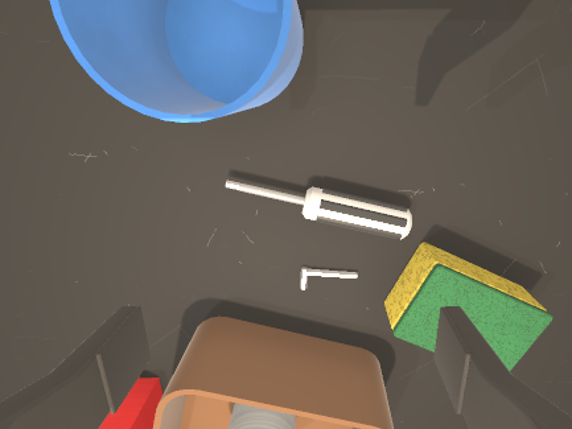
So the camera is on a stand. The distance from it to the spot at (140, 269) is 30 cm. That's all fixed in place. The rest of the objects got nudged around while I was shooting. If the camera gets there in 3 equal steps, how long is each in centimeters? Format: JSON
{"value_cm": 10}
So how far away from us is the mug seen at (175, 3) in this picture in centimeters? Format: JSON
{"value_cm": 22.8}
